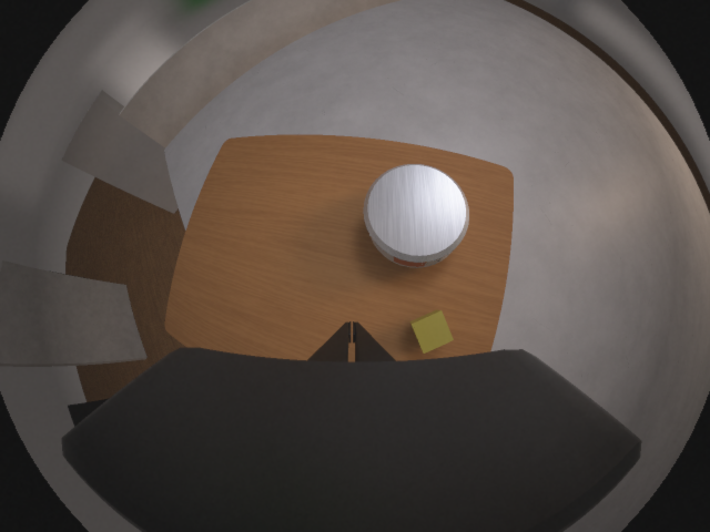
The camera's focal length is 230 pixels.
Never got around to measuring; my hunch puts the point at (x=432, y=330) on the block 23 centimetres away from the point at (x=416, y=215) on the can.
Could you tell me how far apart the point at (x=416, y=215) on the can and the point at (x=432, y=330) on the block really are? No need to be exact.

Just about 9 centimetres.

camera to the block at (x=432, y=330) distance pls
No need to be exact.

That's 16 centimetres.

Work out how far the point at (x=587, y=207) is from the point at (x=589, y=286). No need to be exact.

It's about 9 centimetres.

